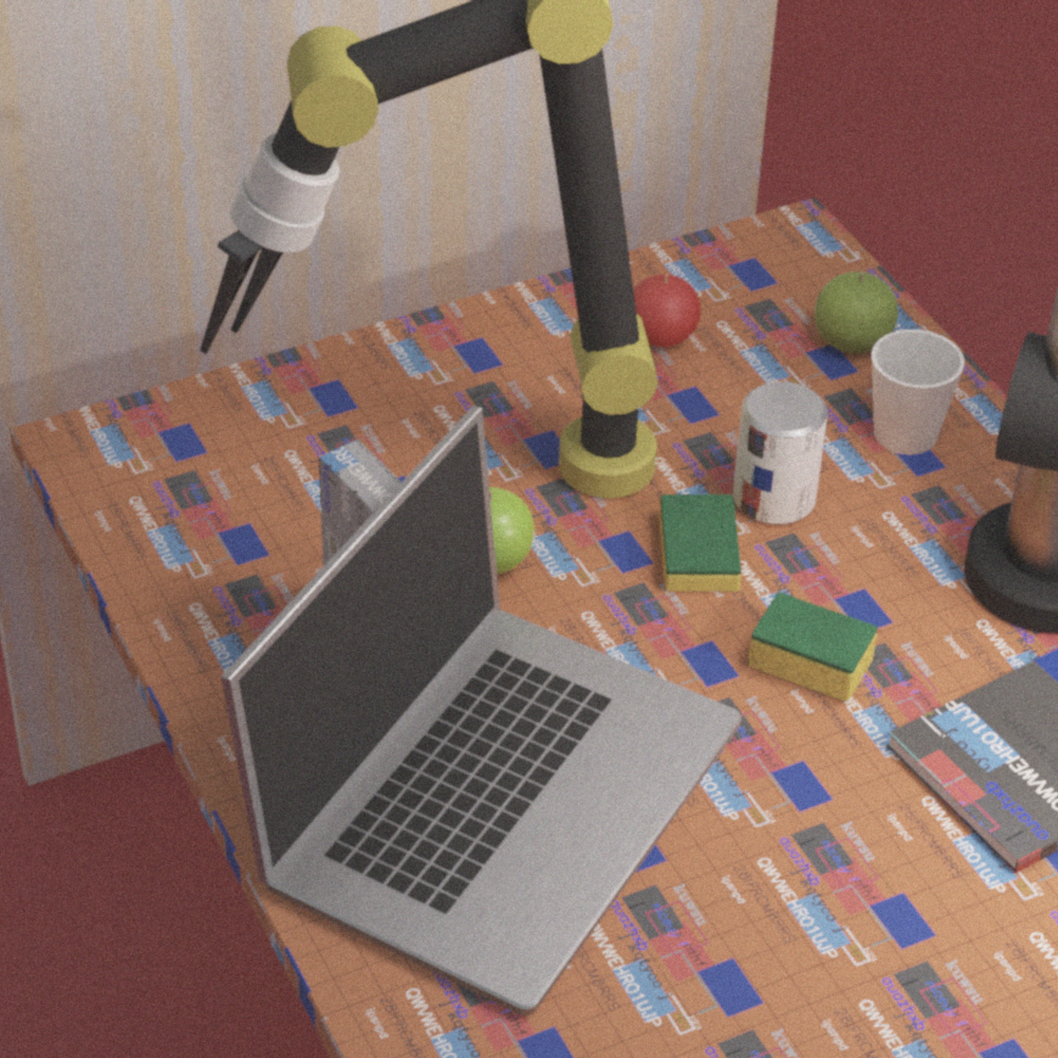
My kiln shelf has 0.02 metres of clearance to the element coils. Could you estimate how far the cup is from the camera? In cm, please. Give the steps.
Real size ≈ 11.2 cm
Endpoints: (917, 330), (917, 453)
Size in pixels = 453 − 330 = 123 px
Focal length ≈ 2620 px
Depth = focal length × real size / size in pixels = 2620 × 11.2 / 123 = 238.6 cm
